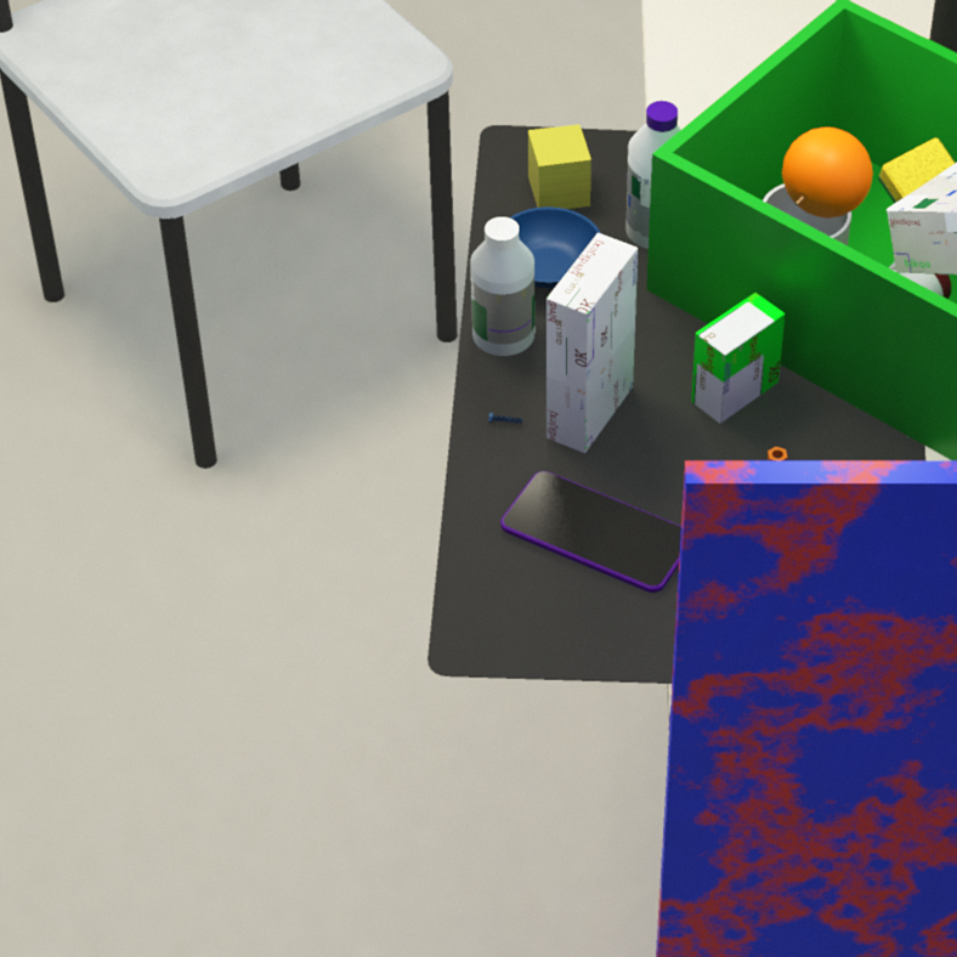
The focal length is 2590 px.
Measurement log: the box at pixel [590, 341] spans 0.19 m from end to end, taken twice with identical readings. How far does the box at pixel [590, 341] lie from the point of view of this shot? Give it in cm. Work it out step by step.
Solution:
True size ≈ 19.0 cm (your figure)
Edge pixels: (586, 451), (593, 240)
Apparent size = √((593 - 586)² + (451 - 240)²) = 211 px
Depth = focal length × true size / apparent size = 2590 × 19.0 / 211 = 233.2 cm
